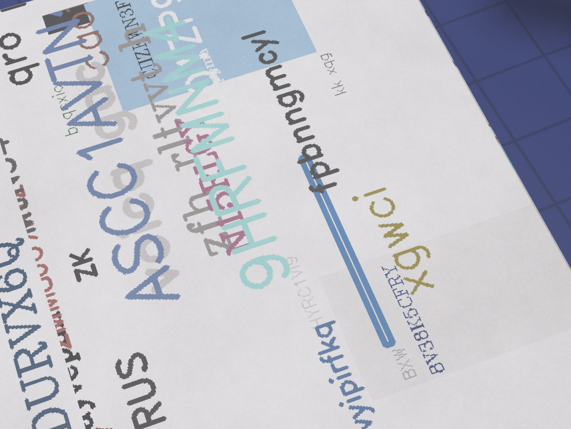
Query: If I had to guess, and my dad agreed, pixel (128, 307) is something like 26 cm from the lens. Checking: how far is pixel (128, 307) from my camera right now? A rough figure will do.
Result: 31 cm
